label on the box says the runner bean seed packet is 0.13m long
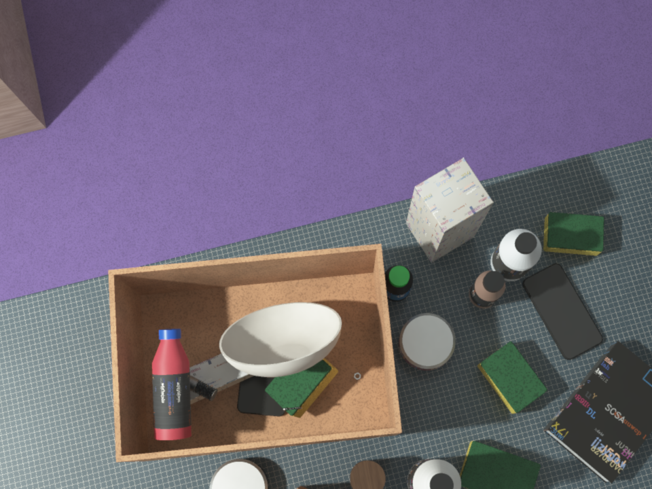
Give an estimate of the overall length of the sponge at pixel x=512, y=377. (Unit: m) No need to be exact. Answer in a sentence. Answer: Along its longest axis, the sponge at pixel x=512, y=377 measures 0.1m.
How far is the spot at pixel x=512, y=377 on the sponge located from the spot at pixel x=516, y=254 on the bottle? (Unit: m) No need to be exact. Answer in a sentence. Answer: As the crow flies, the spot at pixel x=512, y=377 on the sponge to the spot at pixel x=516, y=254 on the bottle is 0.2m.
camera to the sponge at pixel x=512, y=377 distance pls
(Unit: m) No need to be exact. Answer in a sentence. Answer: Seen from the camera, the sponge at pixel x=512, y=377 lies at a depth of 1.4m.
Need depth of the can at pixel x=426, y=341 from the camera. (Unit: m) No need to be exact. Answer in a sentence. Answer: Measured from the camera, the can at pixel x=426, y=341 is 1.4m away.
